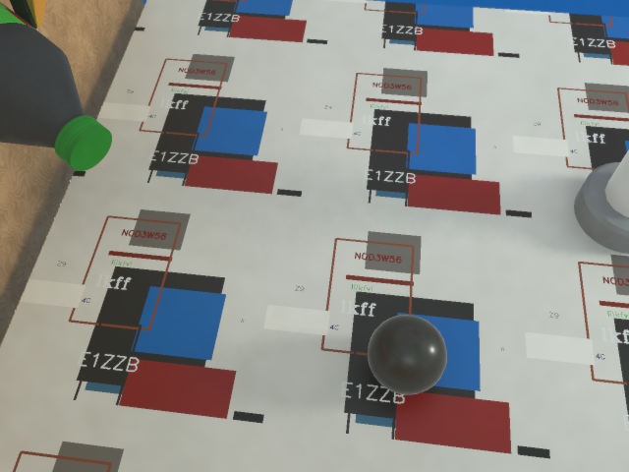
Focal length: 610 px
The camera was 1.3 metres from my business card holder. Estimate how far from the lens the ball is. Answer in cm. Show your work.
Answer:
Real size: about 6.3 cm
Opposite edges: (372, 337), (442, 372)
Size in pixels = sqrt((442 - 372)^2 + (372 - 337)^2) = 78 px
Depth = focal length * real size / size in pixels = 610 * 6.3 / 78 = 49.3 cm
